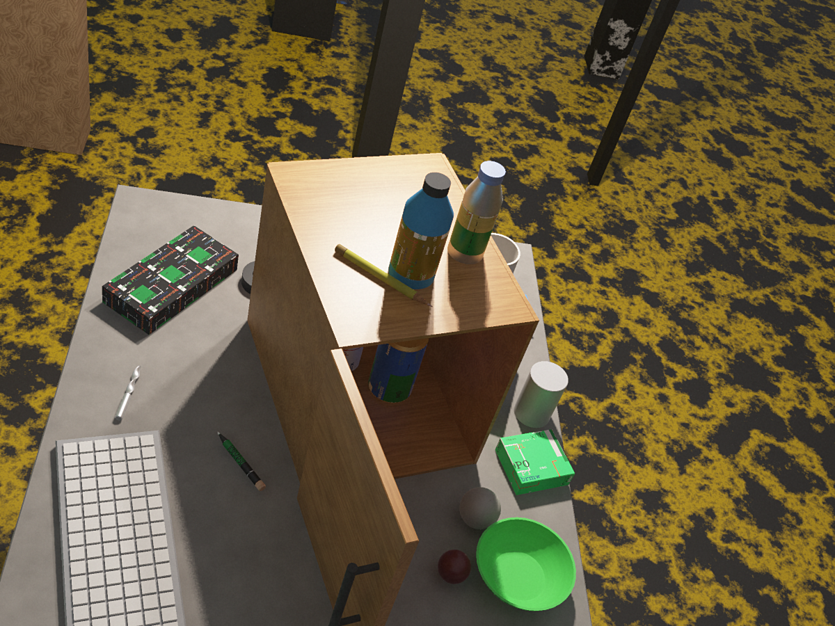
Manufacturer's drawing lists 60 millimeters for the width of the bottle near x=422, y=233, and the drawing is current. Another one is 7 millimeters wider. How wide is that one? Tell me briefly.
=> It works out to 67 millimeters.
